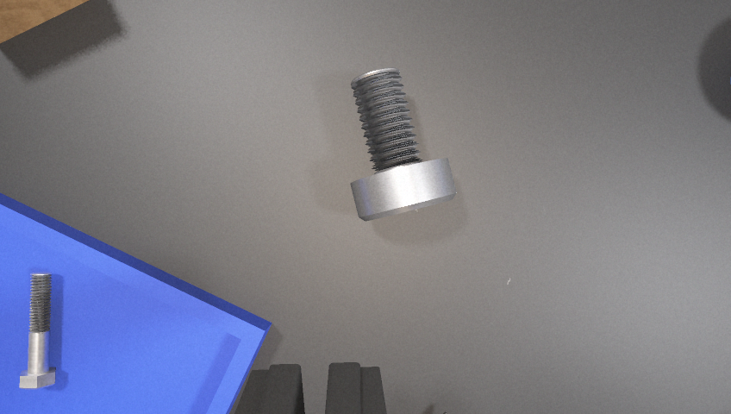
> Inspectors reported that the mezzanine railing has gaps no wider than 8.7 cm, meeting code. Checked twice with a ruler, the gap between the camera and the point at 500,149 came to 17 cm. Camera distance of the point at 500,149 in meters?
0.17 m
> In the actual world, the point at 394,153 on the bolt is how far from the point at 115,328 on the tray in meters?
about 0.109 m
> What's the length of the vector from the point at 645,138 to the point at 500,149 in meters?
about 0.049 m
